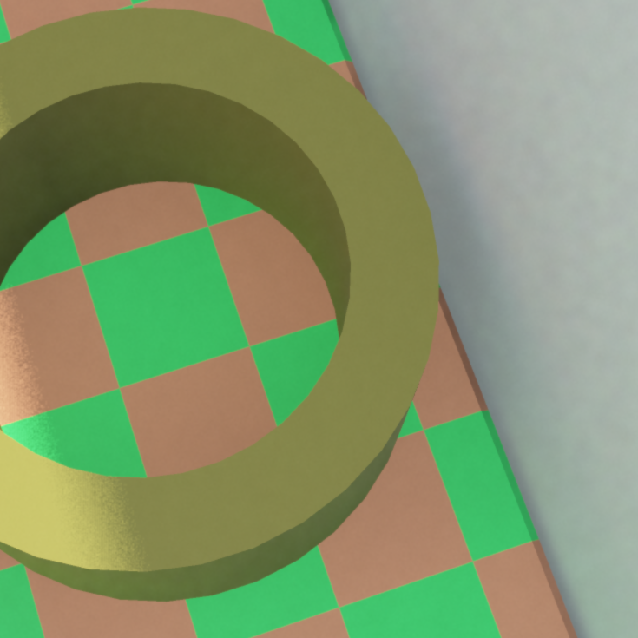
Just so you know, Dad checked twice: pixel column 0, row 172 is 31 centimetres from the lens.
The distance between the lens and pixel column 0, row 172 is 31 centimetres.
